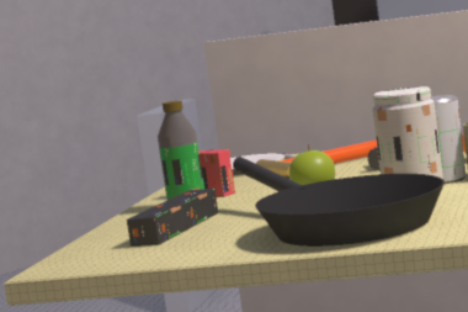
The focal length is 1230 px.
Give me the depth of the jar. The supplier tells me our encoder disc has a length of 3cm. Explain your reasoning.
Actual size: about 8.5 cm
Opposite edges: (375, 138), (437, 131)
Size in pixels = sqrt((437 - 375)^2 + (138 - 131)^2) = 62 px
Distance from the camera = focal length * actual size / size in pixels = 1230 * 8.5 / 62 = 168.6 cm
